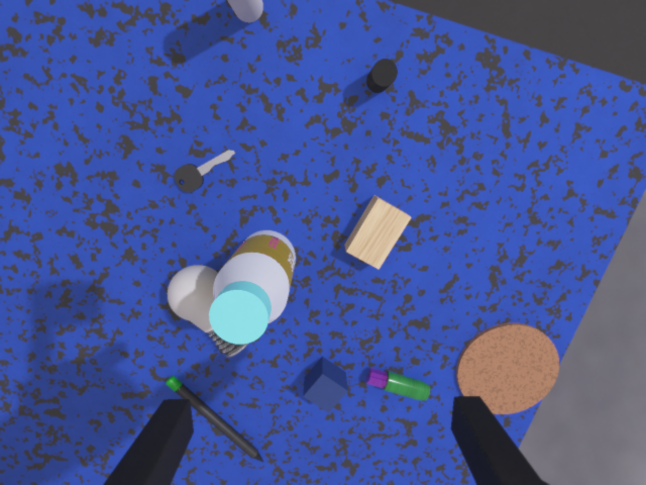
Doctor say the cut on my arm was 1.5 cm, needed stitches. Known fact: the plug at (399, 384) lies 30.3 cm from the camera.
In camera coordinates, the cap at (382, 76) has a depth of 23.1 cm.
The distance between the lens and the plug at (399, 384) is 30.3 cm.
